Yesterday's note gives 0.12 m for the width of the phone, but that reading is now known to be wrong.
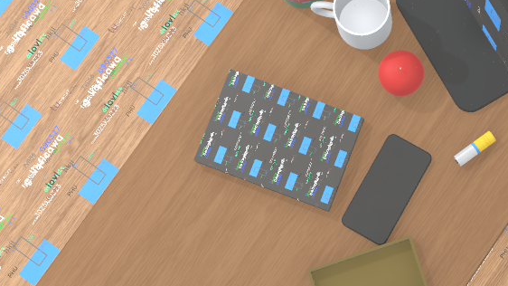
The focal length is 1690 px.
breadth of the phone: 0.07 m
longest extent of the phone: 0.15 m
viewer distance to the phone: 2.48 m
